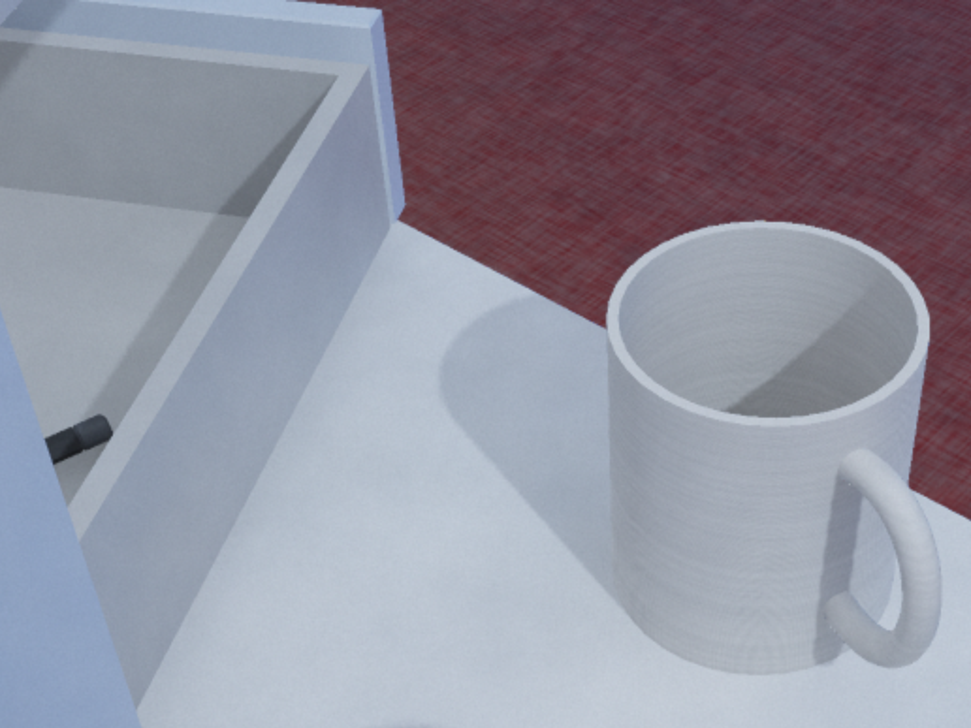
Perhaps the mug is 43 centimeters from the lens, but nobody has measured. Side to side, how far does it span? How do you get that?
Distance ≈ 45.4 cm
Edge pixels: (610, 455), (913, 441)
Apparent size = sqrt((913 - 610)^2 + (455 - 441)^2) = 303 px
Focal length ≈ 1710 px
Actual size = distance * apparent size / focal length = 45.4 * 303 / 1710 = 8.0 cm
